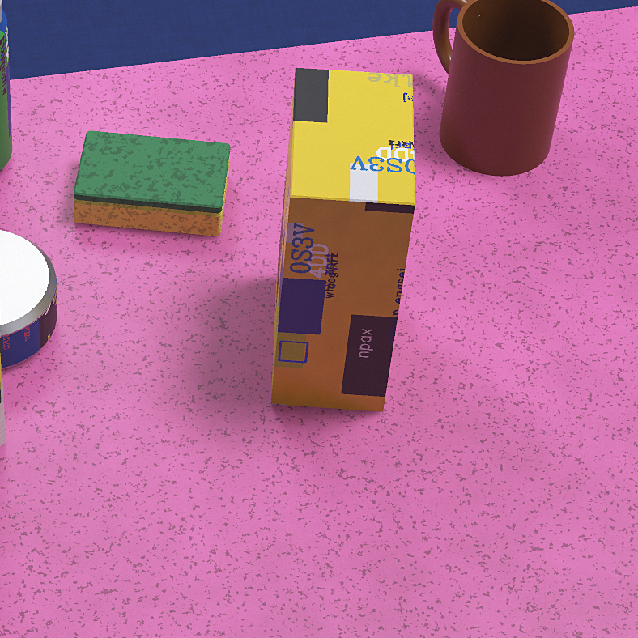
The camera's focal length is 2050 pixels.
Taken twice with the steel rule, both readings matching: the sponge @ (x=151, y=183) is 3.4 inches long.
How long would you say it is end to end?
Based on your figure, 3.4 inches.

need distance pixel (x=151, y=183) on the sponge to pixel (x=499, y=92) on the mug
Straight line: 8.1 inches.

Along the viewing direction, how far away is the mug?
The camera is 46.4 inches from the mug.

